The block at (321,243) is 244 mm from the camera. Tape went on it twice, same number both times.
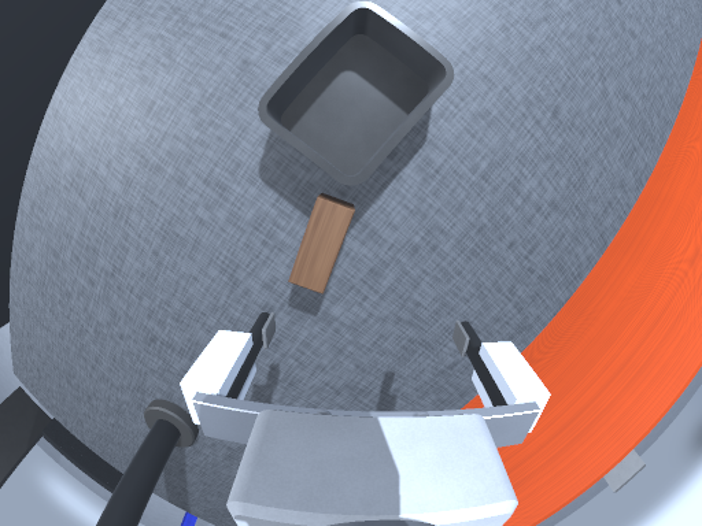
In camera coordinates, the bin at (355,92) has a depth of 248 mm.
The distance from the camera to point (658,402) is 226 mm.
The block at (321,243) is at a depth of 244 mm.
